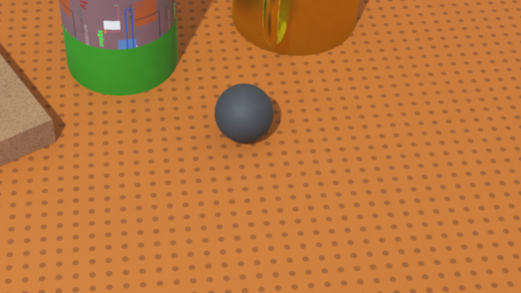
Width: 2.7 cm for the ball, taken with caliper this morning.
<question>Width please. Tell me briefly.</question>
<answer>2.7 cm wide.</answer>
